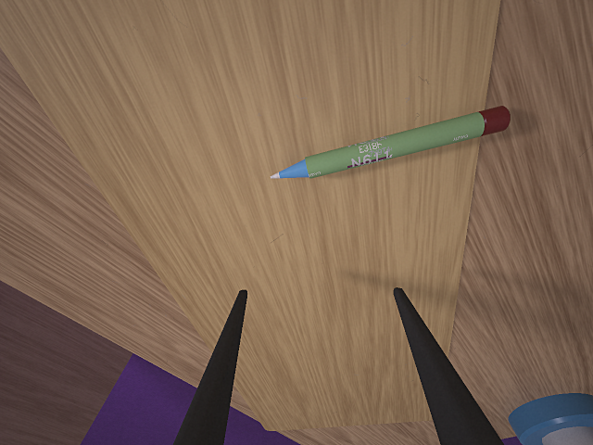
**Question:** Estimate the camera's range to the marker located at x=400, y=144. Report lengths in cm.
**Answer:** 12

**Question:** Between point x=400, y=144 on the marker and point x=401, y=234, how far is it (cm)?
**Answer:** 6.2

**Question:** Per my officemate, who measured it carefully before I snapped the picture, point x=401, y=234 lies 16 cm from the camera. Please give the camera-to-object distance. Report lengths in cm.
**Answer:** 16

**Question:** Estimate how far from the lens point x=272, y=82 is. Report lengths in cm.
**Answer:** 11.7

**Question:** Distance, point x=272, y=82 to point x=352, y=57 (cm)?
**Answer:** 3.6

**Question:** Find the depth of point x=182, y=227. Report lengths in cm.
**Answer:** 16.1

